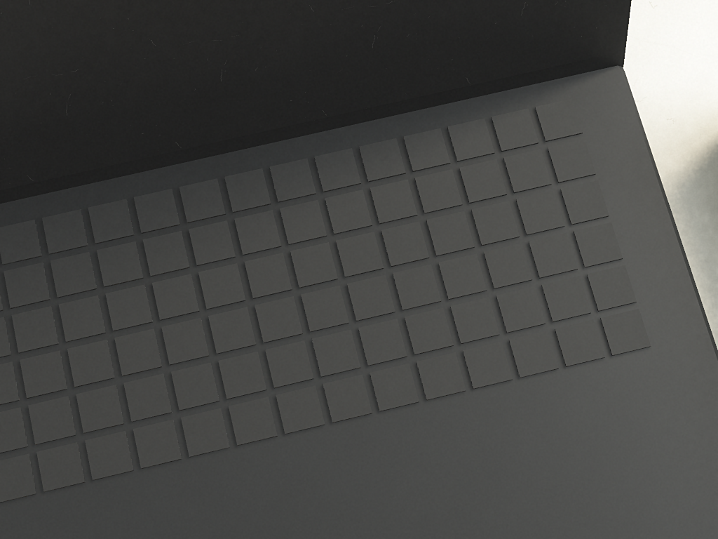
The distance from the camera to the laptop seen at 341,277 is 0.624 m.
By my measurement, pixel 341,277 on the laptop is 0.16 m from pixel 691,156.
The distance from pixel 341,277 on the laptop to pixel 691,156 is 0.16 m.
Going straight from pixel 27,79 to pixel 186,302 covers 0.109 m.
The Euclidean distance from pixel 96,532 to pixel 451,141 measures 0.214 m.
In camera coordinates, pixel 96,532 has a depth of 0.593 m.
